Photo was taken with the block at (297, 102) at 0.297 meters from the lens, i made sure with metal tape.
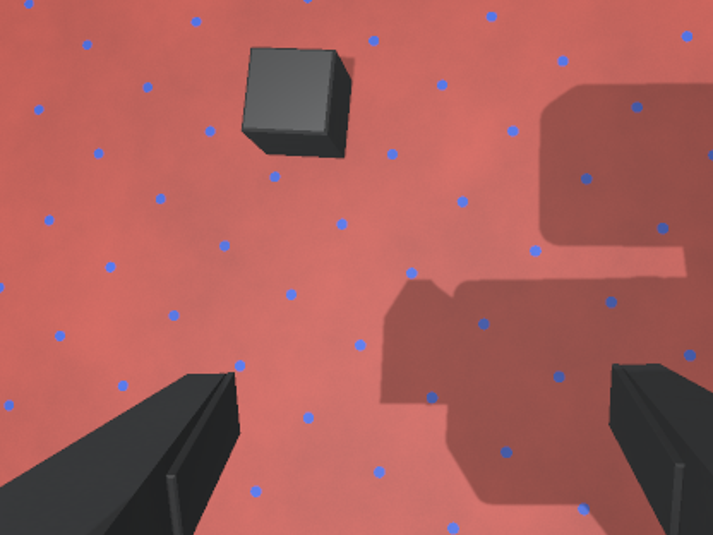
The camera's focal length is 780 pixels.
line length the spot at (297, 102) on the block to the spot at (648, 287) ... 0.153 meters
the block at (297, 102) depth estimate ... 0.297 meters
